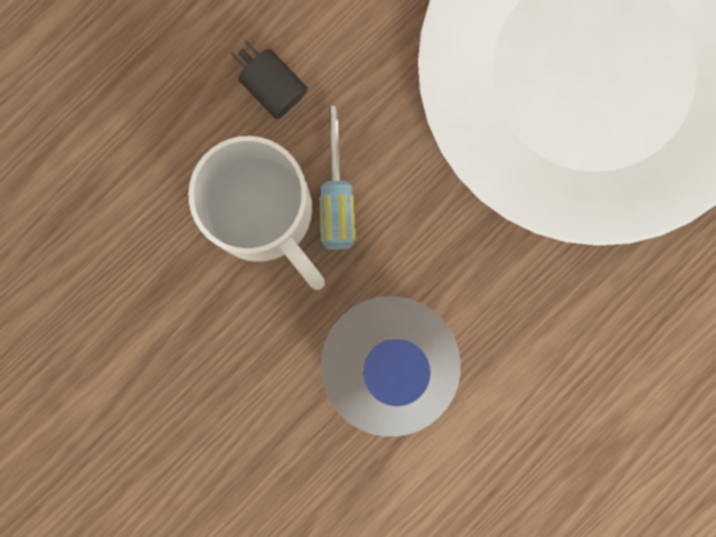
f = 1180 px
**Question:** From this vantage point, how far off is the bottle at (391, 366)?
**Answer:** 526 millimetres

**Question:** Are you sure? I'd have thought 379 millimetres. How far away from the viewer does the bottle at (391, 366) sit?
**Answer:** 526 millimetres

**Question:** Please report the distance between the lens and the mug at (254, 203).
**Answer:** 829 millimetres

